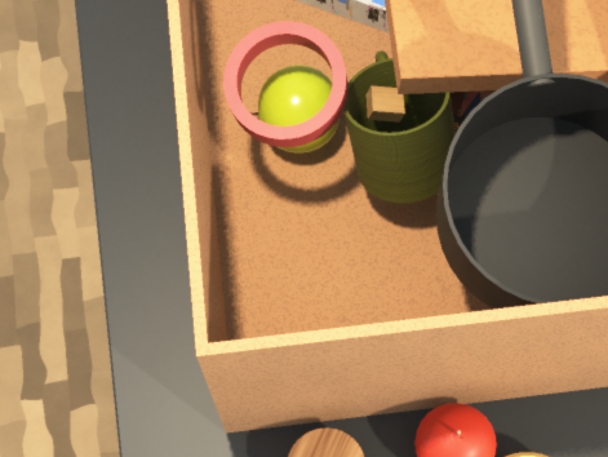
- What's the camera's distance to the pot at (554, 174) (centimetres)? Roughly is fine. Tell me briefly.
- About 101 centimetres from the camera.
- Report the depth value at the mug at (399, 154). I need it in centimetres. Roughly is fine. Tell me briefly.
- 102 centimetres or so.
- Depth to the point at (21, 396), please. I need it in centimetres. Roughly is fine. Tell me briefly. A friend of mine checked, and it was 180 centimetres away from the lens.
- No need to estimate: it's 180 centimetres.
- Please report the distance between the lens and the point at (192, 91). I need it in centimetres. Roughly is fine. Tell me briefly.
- The depth is 102 centimetres.
